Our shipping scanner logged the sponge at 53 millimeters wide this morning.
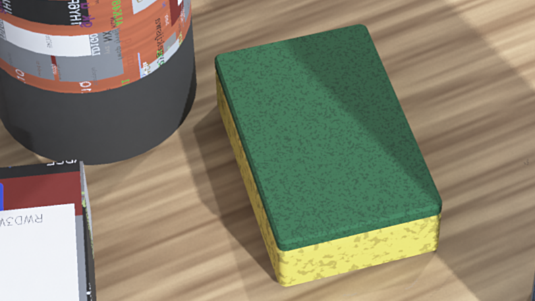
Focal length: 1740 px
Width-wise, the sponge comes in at 53 millimeters.
